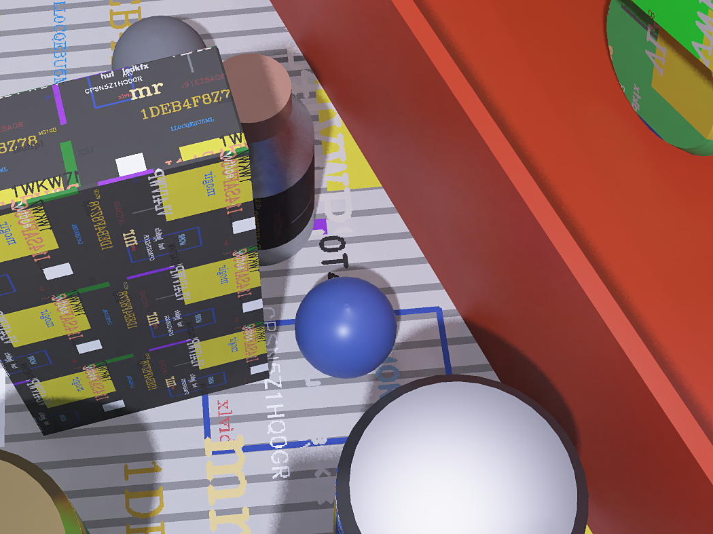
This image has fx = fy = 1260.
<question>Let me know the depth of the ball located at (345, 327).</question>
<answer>0.47 m</answer>
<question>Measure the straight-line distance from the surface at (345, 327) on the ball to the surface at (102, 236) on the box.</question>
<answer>0.132 m</answer>
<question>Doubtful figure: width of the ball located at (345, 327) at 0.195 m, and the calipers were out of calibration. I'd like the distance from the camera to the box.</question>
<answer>0.37 m</answer>
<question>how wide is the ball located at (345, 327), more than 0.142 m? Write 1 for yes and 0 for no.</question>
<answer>0</answer>
